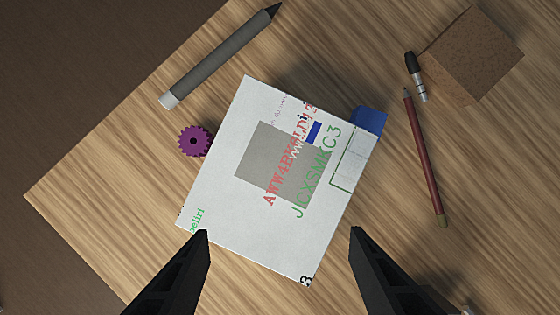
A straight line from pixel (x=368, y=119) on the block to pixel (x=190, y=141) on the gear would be 16.2 centimeters long.
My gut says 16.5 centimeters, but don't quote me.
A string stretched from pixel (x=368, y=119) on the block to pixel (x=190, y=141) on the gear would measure 16.2 centimeters.
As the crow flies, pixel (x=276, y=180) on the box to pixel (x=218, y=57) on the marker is 13.5 centimeters.
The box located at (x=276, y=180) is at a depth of 19.1 centimeters.
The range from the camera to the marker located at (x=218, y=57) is 24.5 centimeters.
